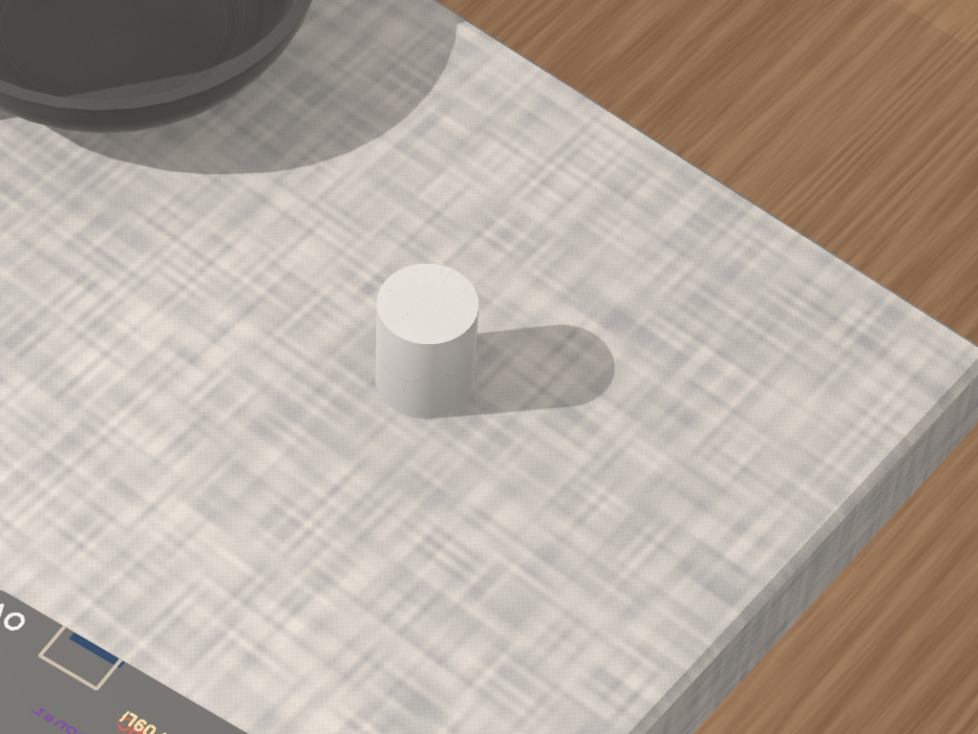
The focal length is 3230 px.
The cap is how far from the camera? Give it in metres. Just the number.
0.673

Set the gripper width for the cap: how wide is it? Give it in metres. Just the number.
0.021

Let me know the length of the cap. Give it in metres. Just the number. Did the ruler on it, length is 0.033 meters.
0.033

